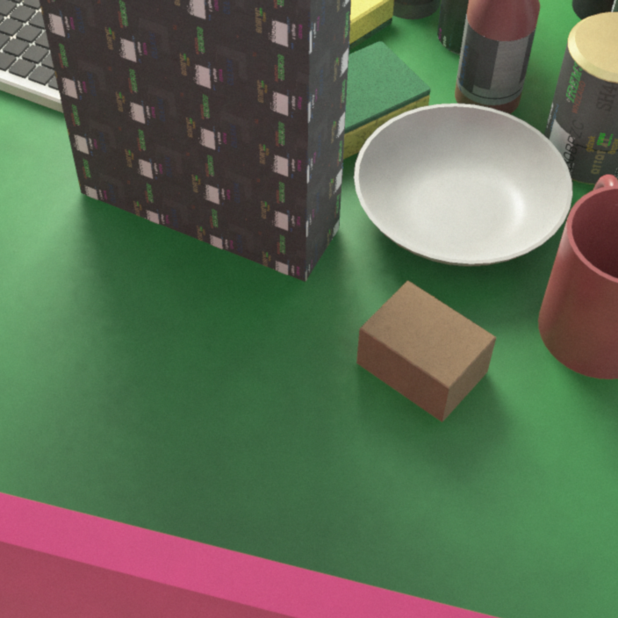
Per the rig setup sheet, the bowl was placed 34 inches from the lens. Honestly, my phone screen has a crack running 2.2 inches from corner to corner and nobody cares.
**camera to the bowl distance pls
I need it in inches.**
34 inches.

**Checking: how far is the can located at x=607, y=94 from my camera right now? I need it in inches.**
31.2 inches.

